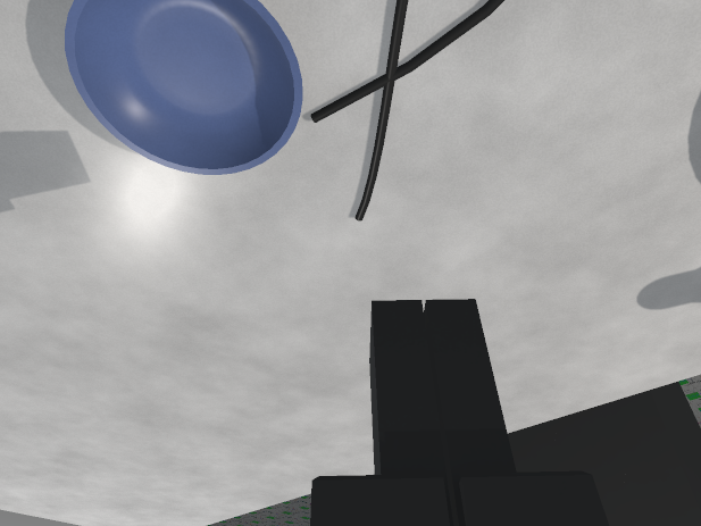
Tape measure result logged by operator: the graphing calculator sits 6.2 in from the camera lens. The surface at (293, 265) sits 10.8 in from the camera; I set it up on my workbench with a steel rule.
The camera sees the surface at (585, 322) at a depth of 12.3 in.
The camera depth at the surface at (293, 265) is 10.8 in.
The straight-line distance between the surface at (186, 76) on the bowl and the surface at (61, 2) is 1.8 in.
